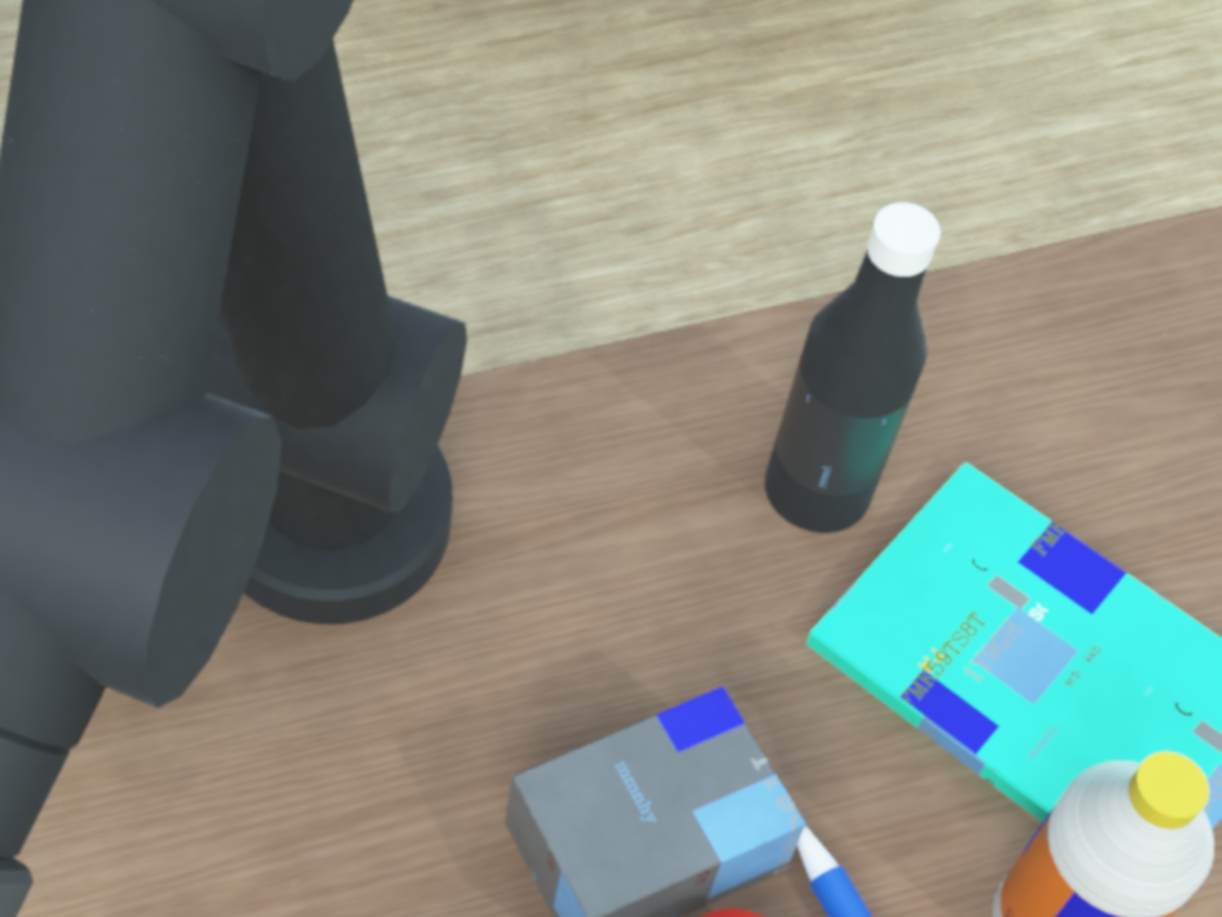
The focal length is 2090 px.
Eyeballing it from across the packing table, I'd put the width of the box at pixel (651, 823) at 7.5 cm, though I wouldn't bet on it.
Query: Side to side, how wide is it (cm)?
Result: 12.7
